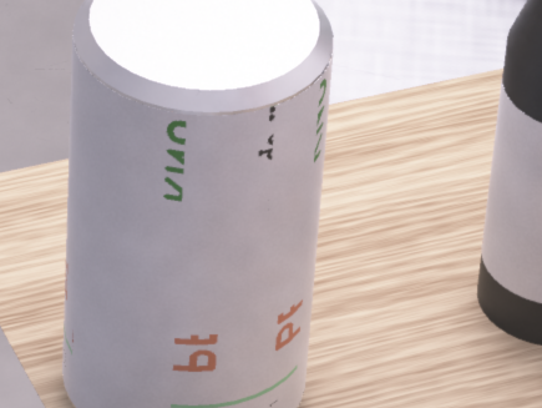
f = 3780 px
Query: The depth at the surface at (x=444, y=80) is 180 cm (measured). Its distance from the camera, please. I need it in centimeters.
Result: 180 cm
